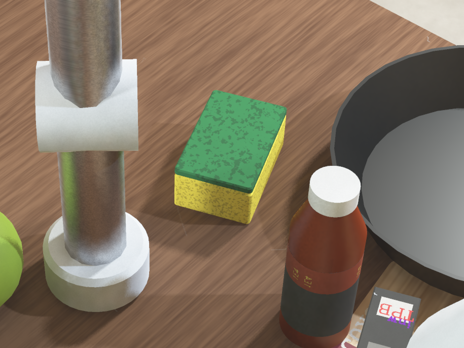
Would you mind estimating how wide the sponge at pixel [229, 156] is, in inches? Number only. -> 2.5
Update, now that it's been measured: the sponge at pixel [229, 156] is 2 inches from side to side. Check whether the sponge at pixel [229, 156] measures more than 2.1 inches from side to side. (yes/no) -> No.
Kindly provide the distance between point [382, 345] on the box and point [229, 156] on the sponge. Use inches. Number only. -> 6.8
